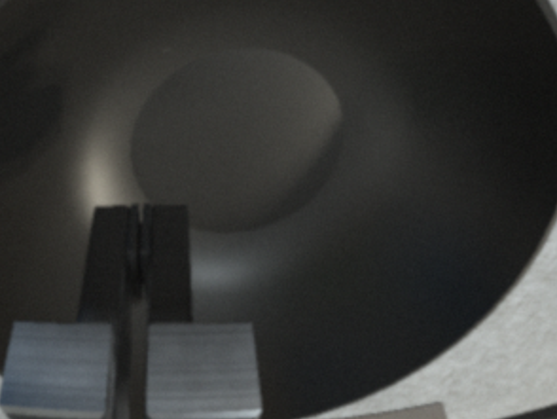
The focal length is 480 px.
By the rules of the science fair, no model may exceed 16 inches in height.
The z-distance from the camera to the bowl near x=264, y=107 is 6 inches.
